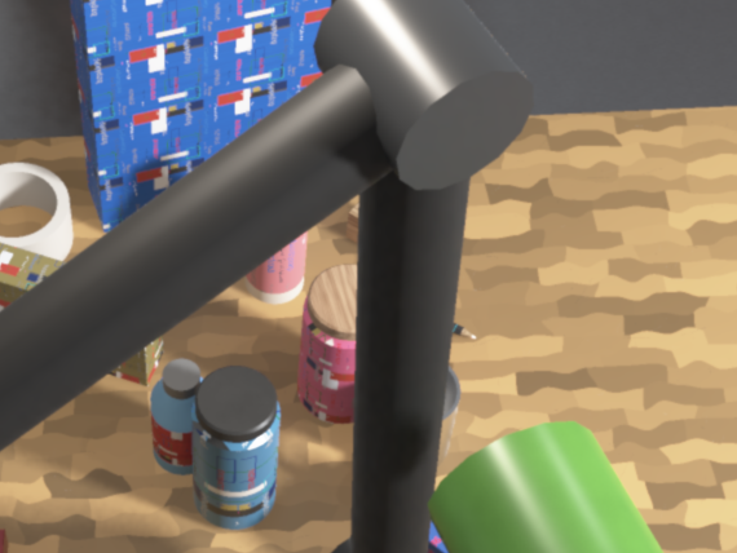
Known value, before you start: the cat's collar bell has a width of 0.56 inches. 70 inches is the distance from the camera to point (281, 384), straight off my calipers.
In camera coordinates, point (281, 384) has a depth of 70 inches.
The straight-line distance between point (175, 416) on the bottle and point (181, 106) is 14 inches.
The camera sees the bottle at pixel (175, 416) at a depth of 64 inches.
